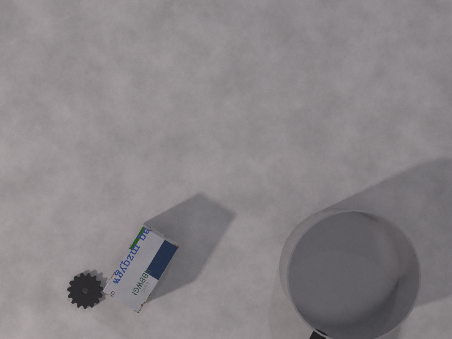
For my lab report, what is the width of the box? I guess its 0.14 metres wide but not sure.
0.06 metres
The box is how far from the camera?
1.44 metres
